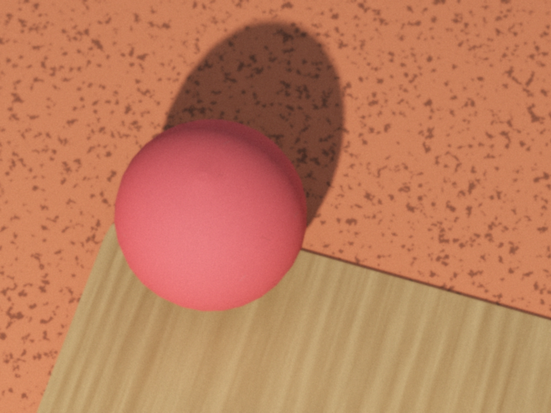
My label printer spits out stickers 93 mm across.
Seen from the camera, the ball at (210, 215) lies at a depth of 374 mm.
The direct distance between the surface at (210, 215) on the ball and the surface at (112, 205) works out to 72 mm.
